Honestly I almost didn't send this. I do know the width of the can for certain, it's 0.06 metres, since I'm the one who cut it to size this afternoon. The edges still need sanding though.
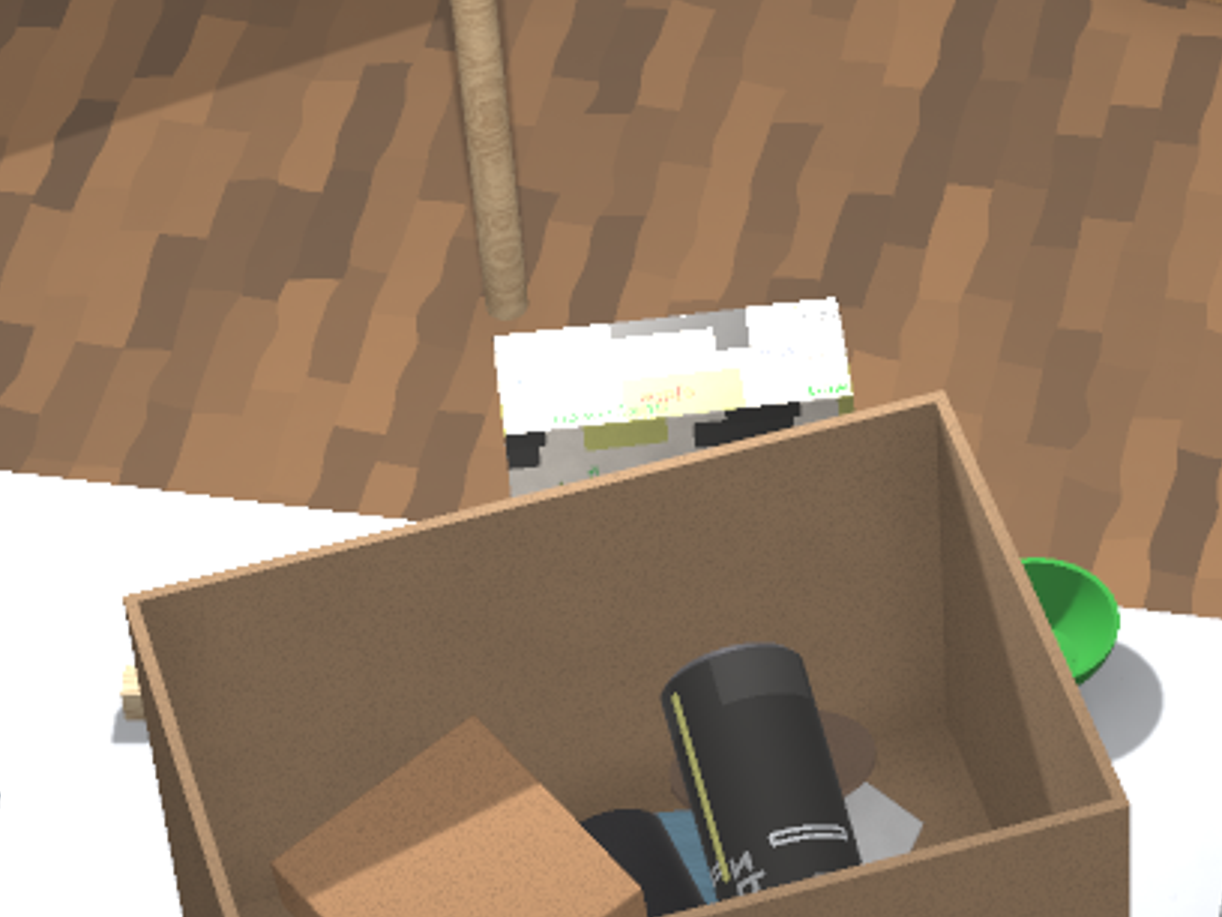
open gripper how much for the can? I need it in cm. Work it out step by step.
Physical size = 6.0 cm (as stated)
Answer: 6.0 cm
